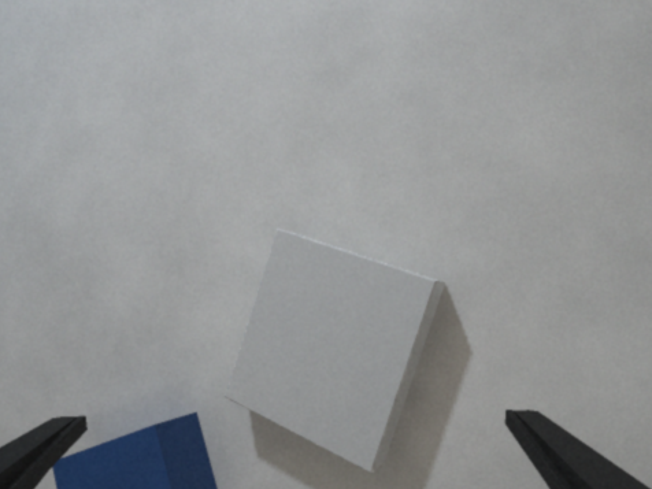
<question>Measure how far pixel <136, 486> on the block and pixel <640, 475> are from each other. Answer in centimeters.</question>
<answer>23.5</answer>
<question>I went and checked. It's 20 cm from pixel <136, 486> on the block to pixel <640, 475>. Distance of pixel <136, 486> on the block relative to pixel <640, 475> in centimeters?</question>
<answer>20</answer>
